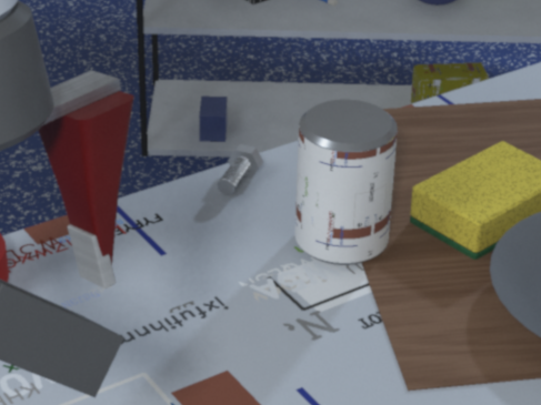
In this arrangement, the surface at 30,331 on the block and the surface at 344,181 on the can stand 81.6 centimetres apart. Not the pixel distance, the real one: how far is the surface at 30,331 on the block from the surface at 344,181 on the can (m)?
0.816
